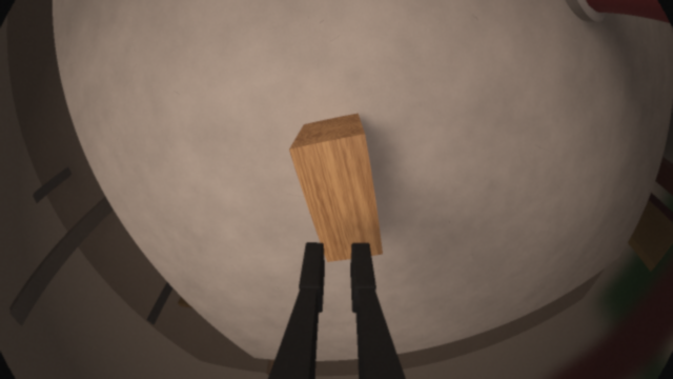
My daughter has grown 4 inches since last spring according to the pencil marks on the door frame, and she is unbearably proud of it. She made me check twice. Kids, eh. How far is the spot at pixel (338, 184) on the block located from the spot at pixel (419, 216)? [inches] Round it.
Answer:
Approximately 5 inches
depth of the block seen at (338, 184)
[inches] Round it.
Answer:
Approximately 5 inches
